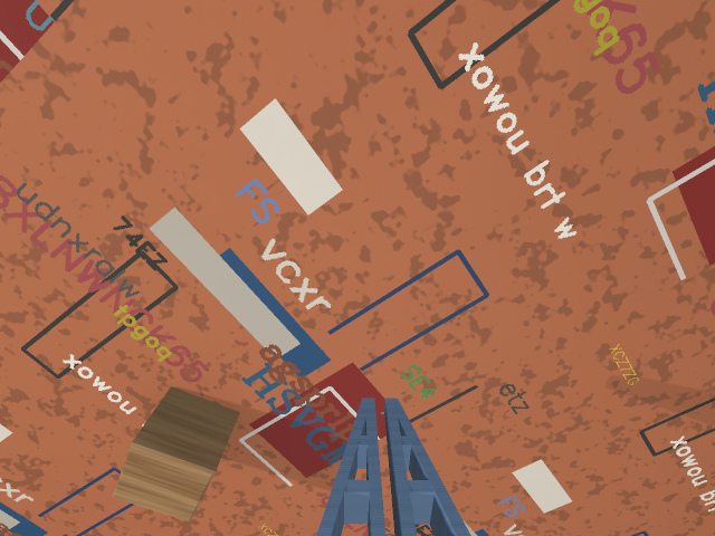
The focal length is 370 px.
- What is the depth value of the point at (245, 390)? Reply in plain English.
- Depth: 19.7 cm.
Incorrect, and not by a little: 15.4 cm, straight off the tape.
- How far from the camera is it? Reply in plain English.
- 15.4 cm.
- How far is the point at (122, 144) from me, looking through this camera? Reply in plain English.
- The depth is 11.7 cm.
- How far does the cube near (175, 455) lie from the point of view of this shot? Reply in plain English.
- The camera is 13 cm from the cube near (175, 455).
